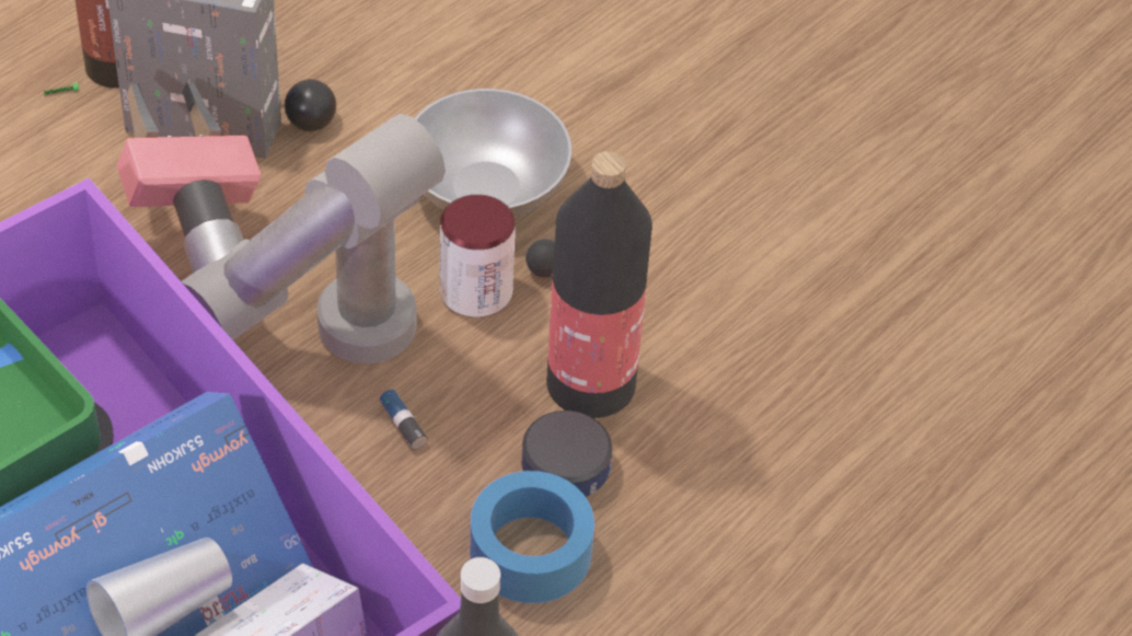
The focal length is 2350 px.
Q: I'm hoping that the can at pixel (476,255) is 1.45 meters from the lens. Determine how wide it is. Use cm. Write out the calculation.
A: Depth ≈ 231.2 cm
Edges: (440, 255), (513, 255)
Apparent size = 513 - 440 = 73 px
Physical size = depth · apparent size / focal length = 231.2 · 73 / 2350 = 7.2 cm
